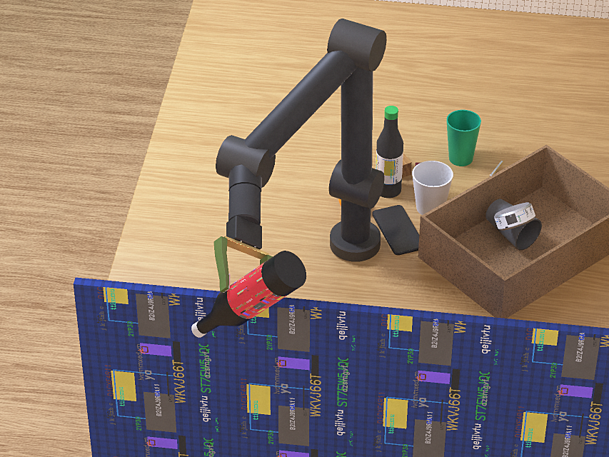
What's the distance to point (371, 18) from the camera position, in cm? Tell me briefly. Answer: Around 484 centimeters.
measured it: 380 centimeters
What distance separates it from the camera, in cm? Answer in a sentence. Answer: The camera is 380 centimeters from point (371, 18).
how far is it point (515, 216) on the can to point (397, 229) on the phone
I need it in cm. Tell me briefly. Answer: 23 centimeters
